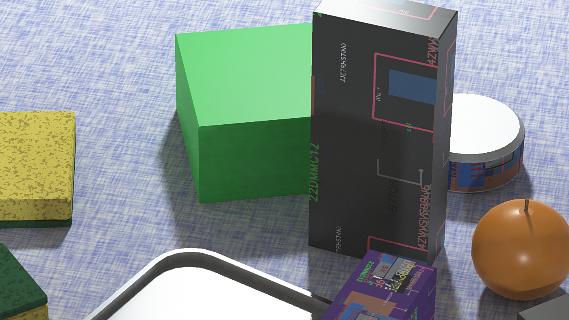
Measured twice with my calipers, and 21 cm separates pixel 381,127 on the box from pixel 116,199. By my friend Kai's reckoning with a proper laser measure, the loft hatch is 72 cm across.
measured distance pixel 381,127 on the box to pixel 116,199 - 21 cm
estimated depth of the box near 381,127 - 147 cm
